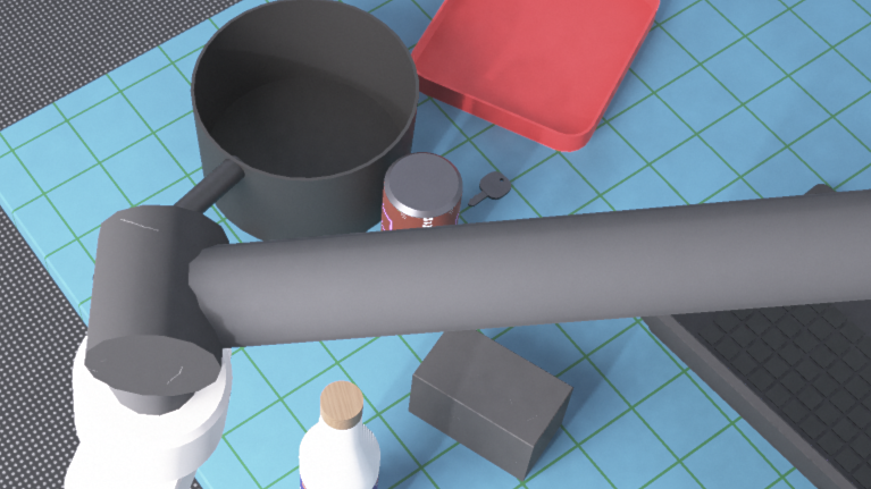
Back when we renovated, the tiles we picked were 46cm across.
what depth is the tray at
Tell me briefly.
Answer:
Estimated at 150.3cm.
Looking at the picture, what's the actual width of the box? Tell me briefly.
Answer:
Maybe 12cm.
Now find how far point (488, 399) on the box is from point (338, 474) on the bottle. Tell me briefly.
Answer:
Looks like 17.8cm.
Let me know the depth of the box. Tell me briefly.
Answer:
Looks like 122.8cm.
